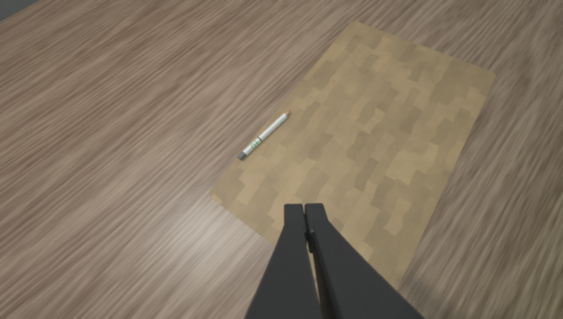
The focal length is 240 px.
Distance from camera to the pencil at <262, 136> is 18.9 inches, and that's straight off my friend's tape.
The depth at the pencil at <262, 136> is 18.9 inches.
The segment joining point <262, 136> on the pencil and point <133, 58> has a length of 17.1 inches.
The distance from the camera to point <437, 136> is 18.4 inches.
